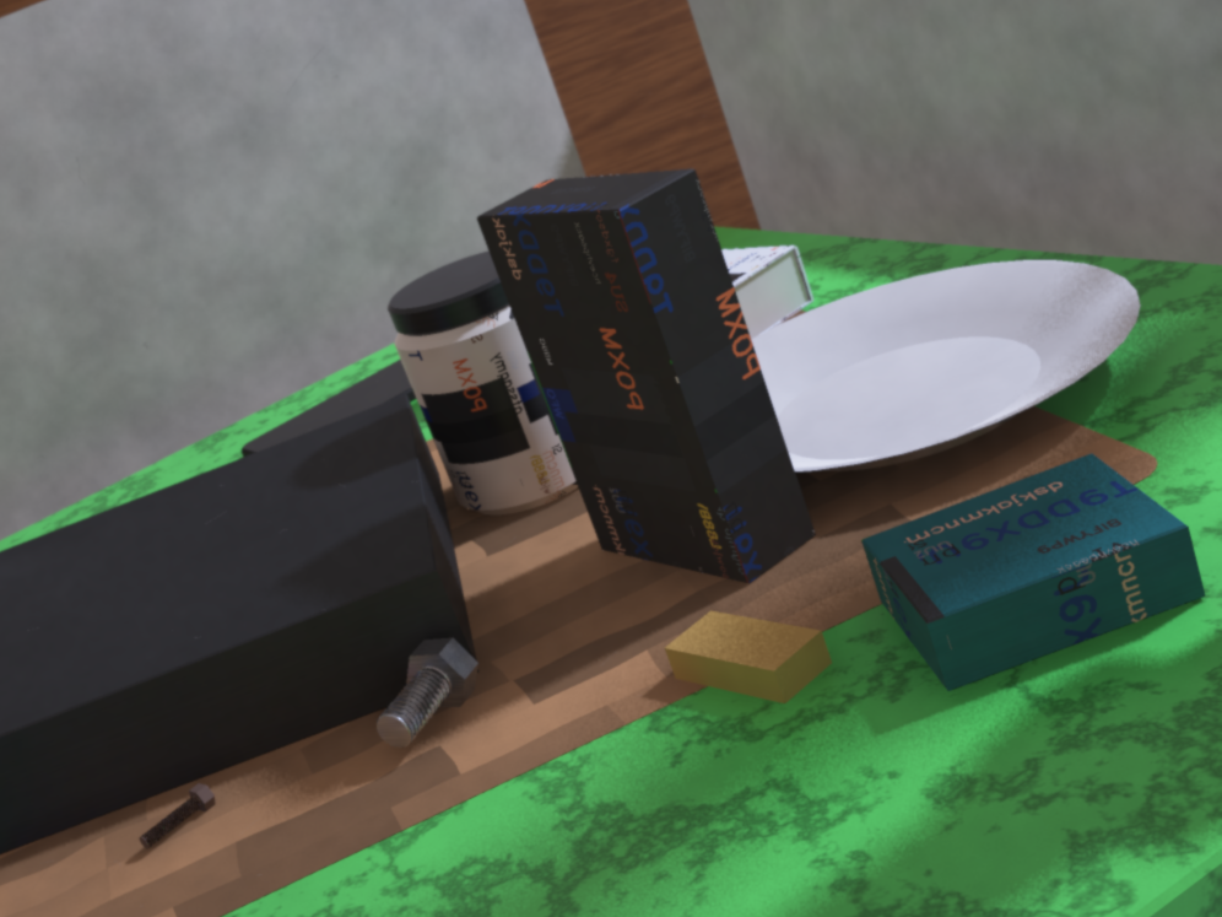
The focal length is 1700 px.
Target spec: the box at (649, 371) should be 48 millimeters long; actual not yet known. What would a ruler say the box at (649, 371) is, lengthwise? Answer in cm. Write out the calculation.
Depth ≈ 69.8 cm
Opposite edges: (580, 177), (712, 574)
Apparent span = sqrt((712 - 580)^2 + (574 - 177)^2) = 418 px
True span = depth * apparent span / focal length = 69.8 * 418 / 1700 = 17.2 cm
